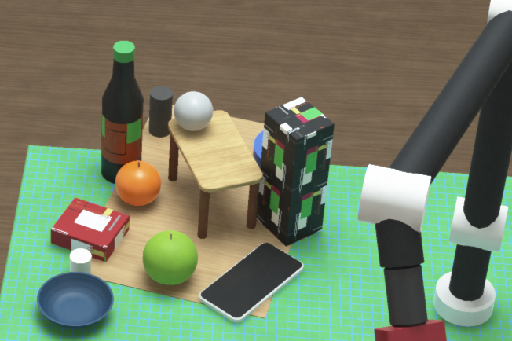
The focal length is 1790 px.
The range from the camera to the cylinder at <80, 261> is 2.48m.
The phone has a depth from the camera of 2.48m.
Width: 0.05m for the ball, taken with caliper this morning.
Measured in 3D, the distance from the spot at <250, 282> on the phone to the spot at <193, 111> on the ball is 0.24m.
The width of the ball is 0.05m.
